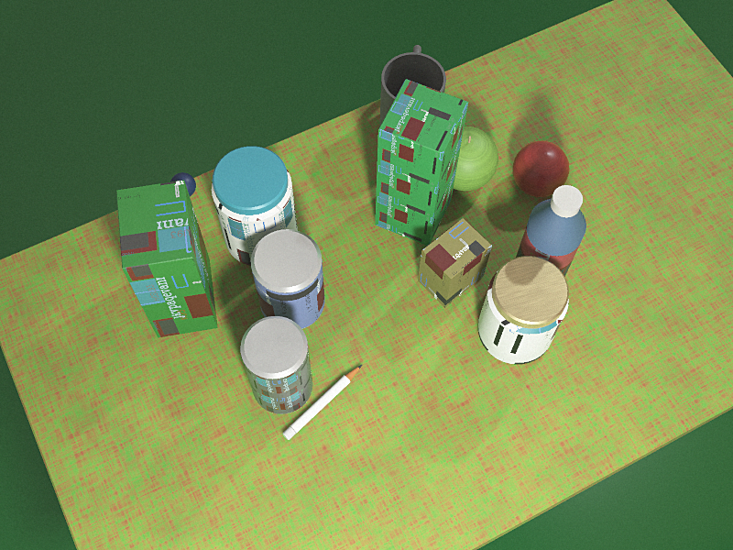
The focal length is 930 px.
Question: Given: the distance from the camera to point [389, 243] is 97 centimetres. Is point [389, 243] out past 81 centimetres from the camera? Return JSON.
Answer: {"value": true}

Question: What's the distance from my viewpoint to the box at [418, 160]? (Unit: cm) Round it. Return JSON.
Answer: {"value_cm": 84}

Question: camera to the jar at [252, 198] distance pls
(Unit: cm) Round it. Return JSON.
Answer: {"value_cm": 86}

